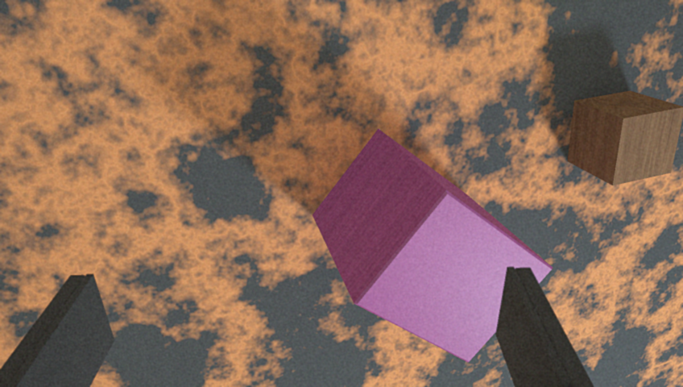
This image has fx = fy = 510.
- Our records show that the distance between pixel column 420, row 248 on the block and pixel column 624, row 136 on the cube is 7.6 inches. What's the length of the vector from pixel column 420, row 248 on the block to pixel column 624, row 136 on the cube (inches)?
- 7.6 inches
